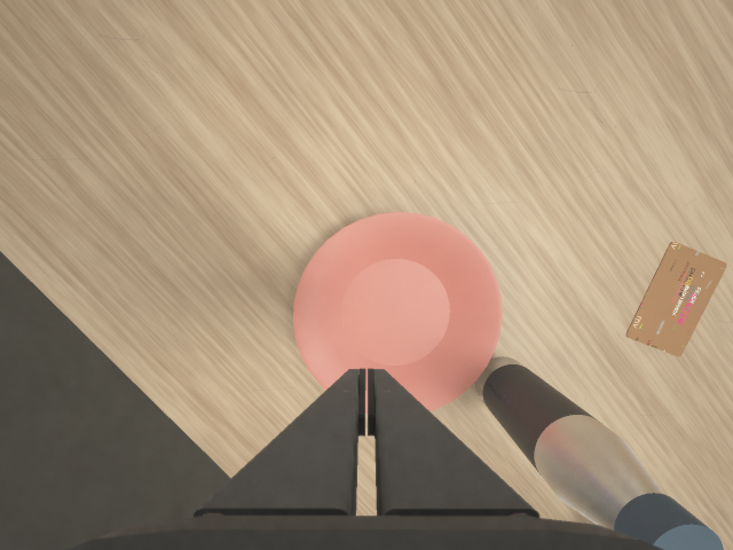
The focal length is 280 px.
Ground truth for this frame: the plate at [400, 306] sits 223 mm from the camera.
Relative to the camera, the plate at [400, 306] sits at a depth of 223 mm.
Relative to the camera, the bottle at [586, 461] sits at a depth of 133 mm.
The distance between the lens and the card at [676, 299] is 233 mm.
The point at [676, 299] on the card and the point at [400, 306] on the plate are 231 mm apart.
